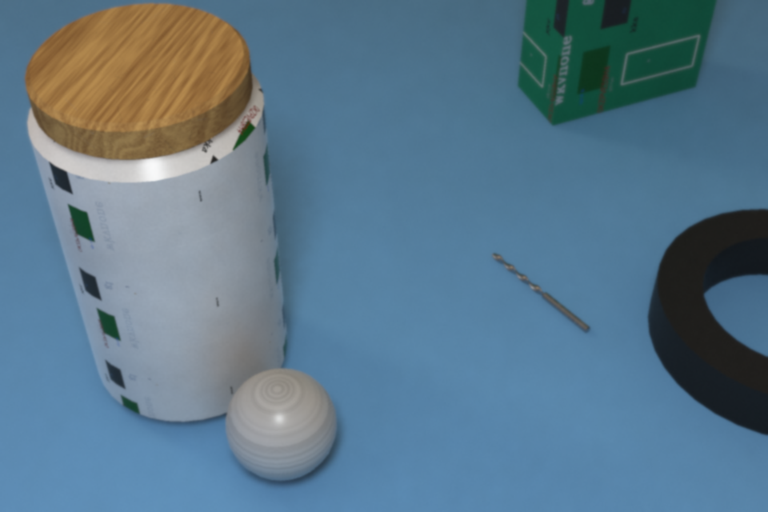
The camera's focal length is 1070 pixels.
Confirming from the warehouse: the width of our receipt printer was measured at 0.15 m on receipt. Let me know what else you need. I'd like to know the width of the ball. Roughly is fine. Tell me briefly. For the ball, the width is 0.04 m.
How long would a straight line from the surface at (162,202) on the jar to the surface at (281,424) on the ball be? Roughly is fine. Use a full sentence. Taking depth into account, the surface at (162,202) on the jar and the surface at (281,424) on the ball are 0.1 m apart.
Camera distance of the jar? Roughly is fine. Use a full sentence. The jar has a depth from the camera of 0.35 m.
